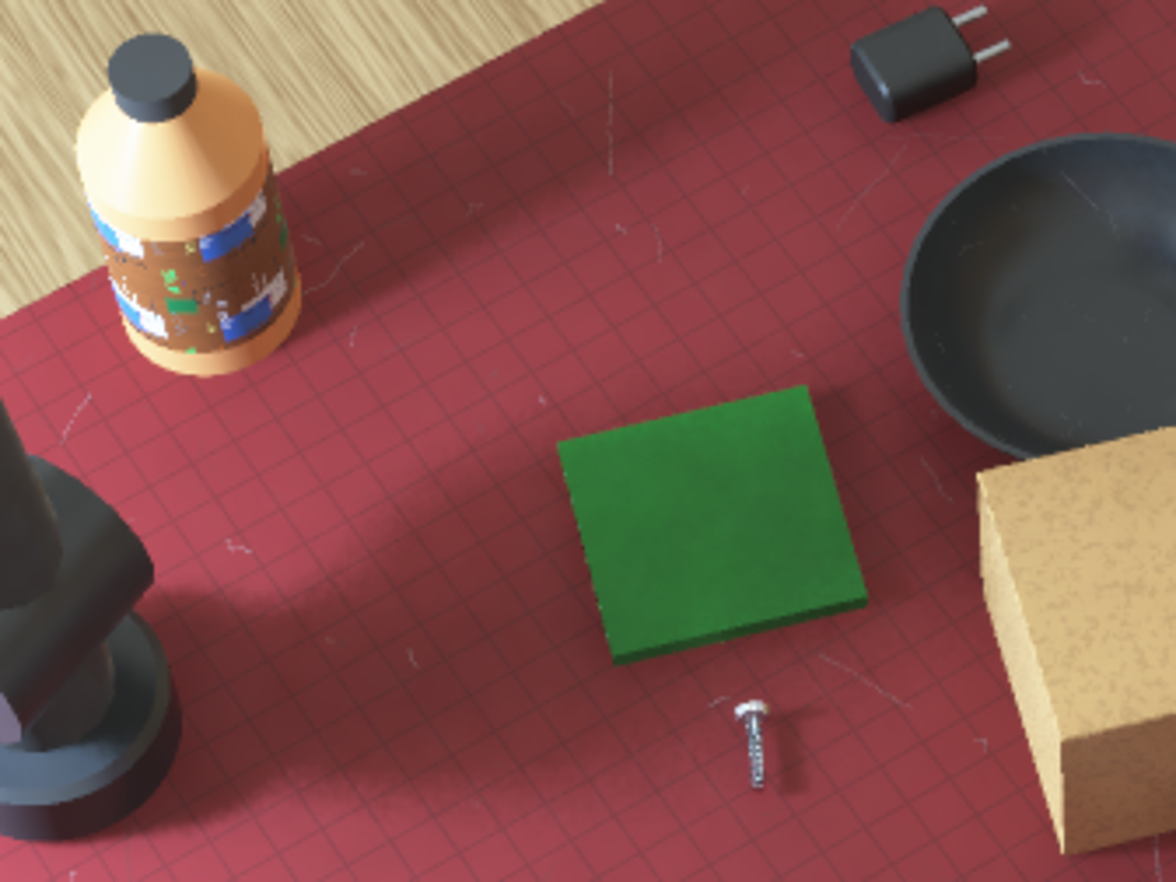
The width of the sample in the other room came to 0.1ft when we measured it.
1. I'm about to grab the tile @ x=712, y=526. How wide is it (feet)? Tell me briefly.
Close to 0.3ft.
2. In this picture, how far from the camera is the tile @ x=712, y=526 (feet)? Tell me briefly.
6.5ft.
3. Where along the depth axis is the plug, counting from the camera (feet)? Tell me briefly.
Around 6.8ft.
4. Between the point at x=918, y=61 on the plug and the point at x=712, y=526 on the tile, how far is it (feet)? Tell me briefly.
Close to 0.7ft.
